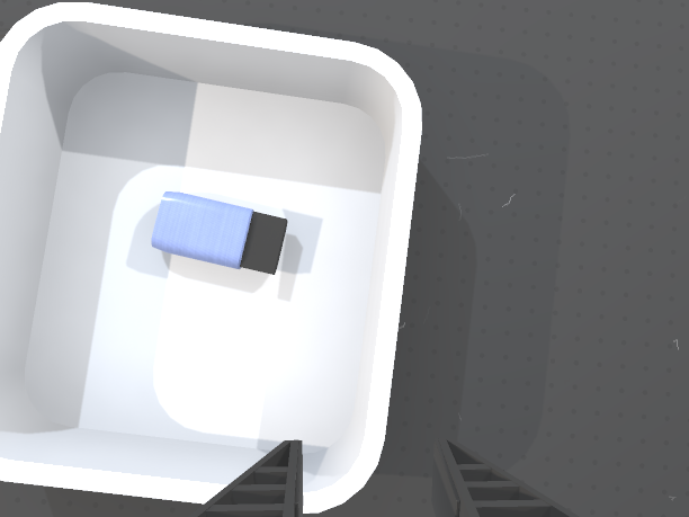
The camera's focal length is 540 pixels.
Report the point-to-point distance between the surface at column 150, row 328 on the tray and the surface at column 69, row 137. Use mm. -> around 90 millimetres
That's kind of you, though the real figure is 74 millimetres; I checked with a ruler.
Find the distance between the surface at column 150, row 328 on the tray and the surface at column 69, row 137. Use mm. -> 74 millimetres
